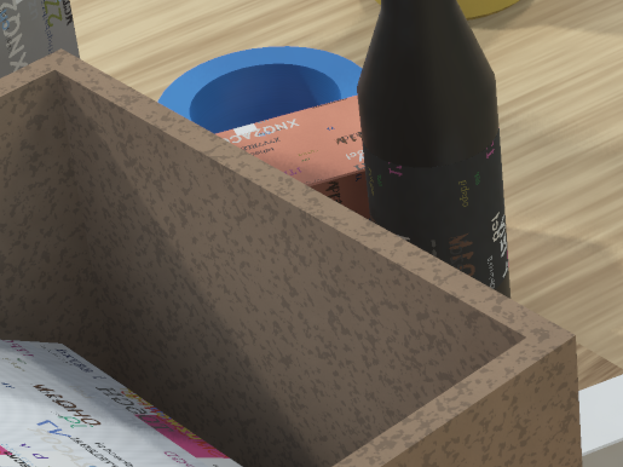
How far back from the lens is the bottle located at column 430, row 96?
approx. 100.9 centimeters
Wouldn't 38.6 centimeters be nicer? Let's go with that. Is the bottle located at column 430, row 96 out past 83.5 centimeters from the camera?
yep
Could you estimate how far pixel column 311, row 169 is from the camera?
approx. 109.9 centimeters
